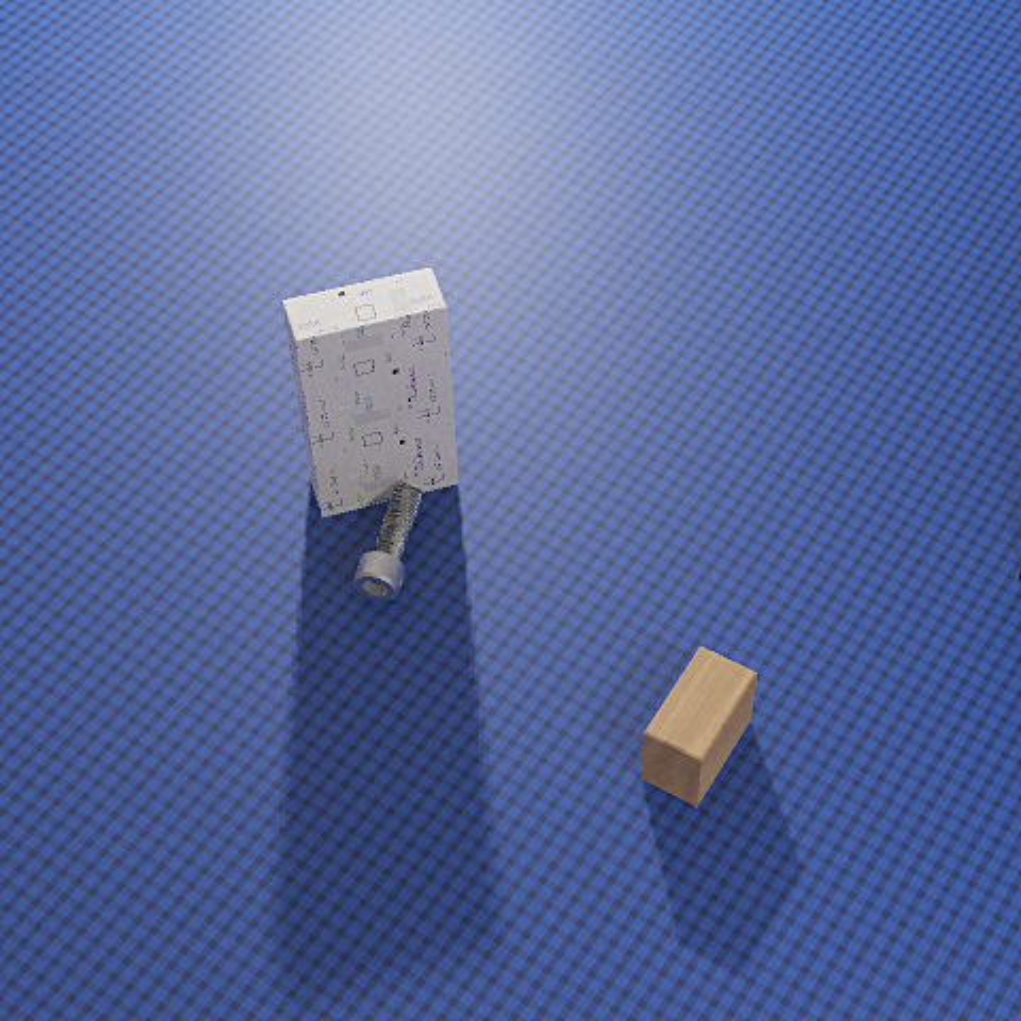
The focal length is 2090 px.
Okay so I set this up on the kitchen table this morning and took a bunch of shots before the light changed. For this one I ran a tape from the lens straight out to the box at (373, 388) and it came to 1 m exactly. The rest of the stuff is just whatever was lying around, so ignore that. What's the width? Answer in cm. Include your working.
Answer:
Depth ≈ 100.0 cm (as stated)
Edges: (298, 404), (449, 380)
Apparent span = sqrt((449 - 298)^2 + (404 - 380)^2) = 153 px
True span = depth * apparent span / focal length = 100.0 * 153 / 2090 = 7.3 cm
